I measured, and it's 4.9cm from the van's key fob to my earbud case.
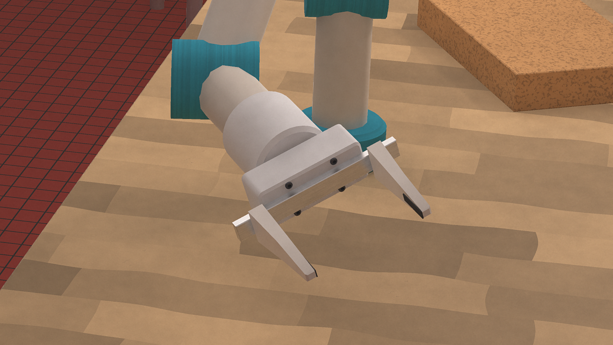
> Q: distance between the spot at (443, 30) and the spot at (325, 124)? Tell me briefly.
Around 31cm, point to point.
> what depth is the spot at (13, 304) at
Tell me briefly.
About 135cm from the camera.
